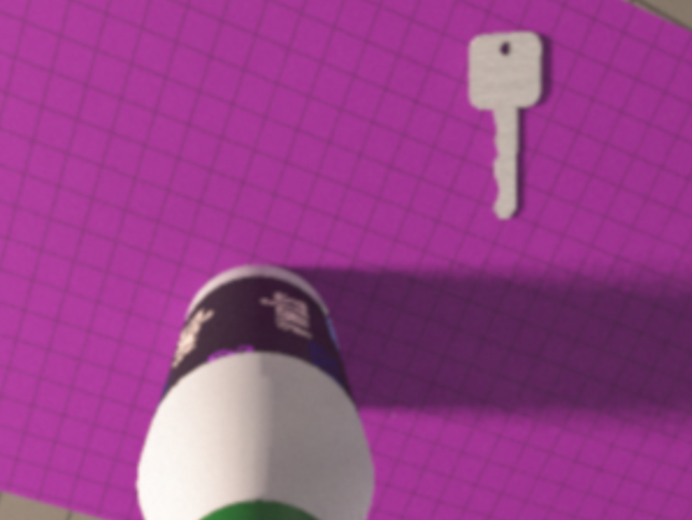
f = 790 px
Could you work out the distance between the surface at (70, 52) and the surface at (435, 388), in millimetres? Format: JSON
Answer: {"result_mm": 156}
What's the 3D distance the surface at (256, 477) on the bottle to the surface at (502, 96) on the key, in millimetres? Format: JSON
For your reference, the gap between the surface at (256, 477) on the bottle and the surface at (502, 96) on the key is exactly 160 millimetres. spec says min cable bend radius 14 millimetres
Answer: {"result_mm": 160}
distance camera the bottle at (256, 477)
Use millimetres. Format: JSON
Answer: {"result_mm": 133}
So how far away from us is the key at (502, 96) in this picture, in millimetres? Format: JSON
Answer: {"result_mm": 252}
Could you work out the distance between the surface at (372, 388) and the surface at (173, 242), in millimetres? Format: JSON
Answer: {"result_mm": 83}
